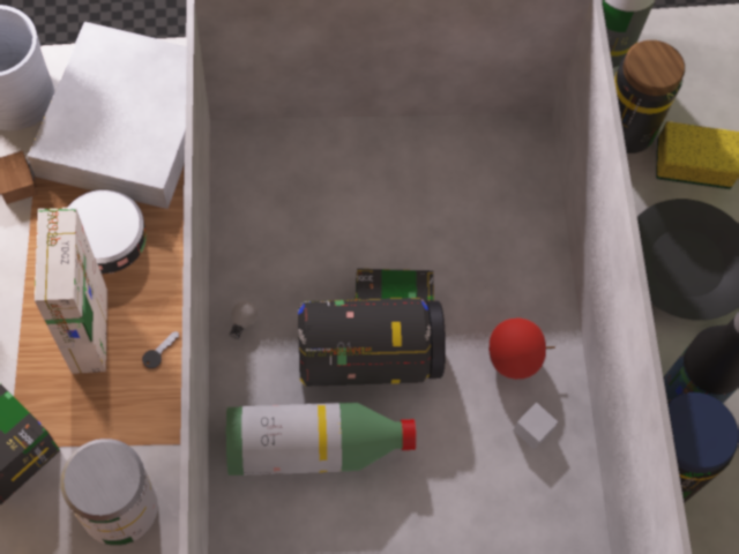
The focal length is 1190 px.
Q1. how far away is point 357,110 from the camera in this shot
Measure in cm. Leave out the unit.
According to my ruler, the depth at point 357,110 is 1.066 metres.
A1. 106.6

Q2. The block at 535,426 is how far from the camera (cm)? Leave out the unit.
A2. 93.8

